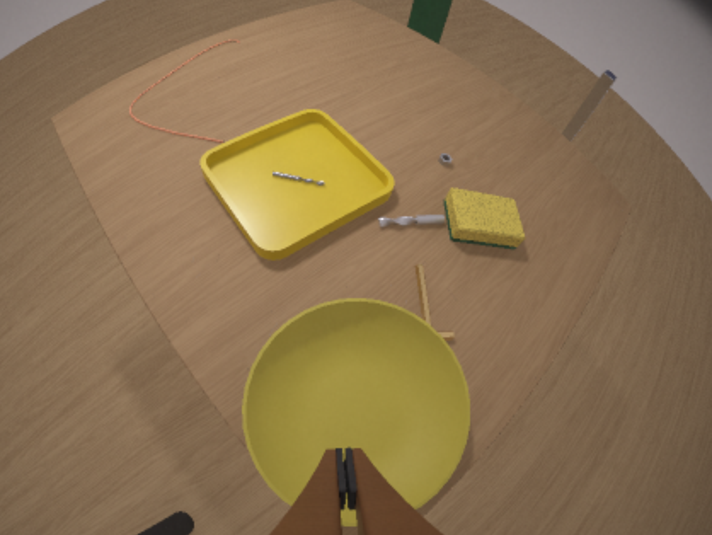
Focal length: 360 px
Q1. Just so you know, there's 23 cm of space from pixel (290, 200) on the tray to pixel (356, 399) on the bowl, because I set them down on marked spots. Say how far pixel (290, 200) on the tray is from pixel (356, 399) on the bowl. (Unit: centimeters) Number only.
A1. 23

